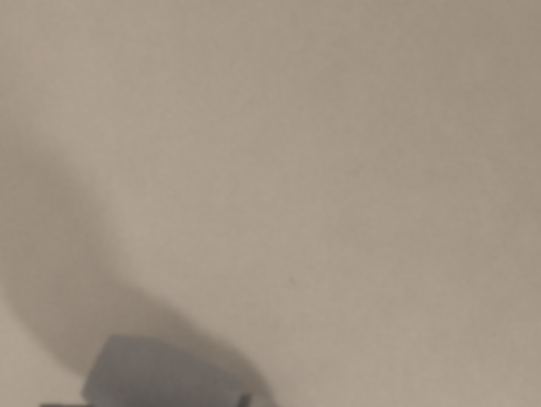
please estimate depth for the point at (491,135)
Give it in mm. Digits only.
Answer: 140
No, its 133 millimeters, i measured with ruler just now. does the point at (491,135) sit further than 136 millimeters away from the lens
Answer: no
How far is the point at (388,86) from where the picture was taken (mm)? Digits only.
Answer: 132
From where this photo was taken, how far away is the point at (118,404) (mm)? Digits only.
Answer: 117
